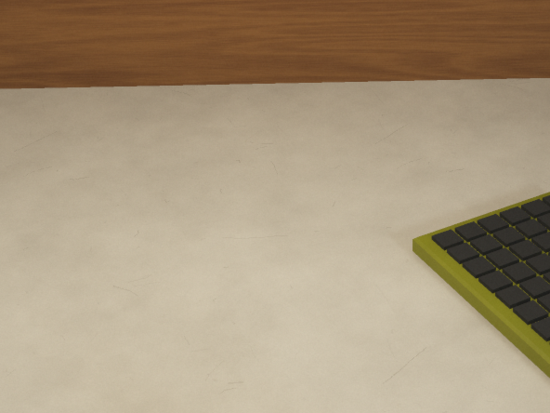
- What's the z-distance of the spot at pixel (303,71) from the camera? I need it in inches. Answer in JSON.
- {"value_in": 39.3}
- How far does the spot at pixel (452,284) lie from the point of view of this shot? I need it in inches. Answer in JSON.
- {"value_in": 28.5}
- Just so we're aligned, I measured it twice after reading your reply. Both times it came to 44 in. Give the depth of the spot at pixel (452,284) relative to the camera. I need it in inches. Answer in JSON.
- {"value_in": 44}
